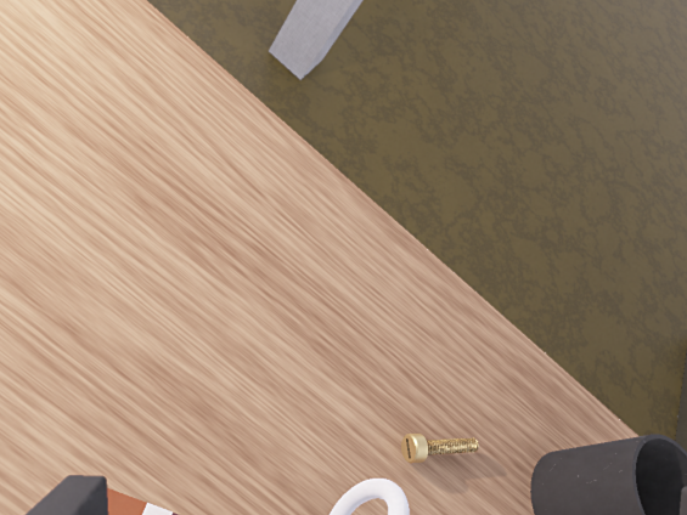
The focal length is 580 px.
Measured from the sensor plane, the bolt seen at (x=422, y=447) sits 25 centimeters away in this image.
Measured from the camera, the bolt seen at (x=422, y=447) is 25 centimeters away.
